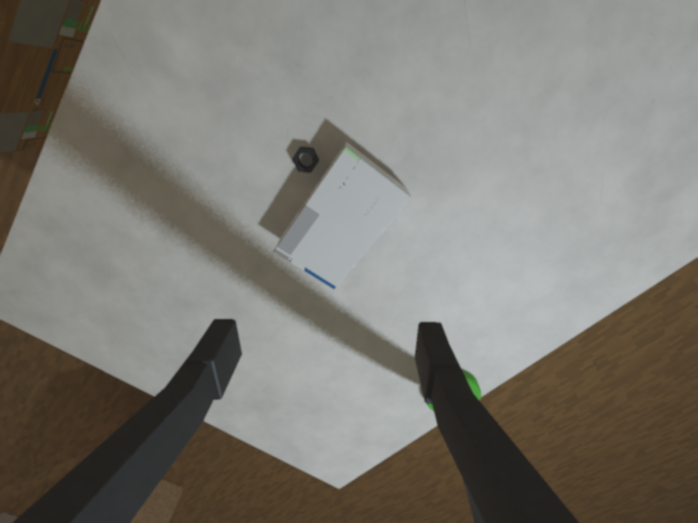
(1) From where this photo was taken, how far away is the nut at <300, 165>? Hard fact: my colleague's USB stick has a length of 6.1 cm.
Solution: The nut at <300, 165> sits about 36.4 cm away.
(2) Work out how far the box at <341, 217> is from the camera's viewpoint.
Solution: Approximately 36.1 cm.
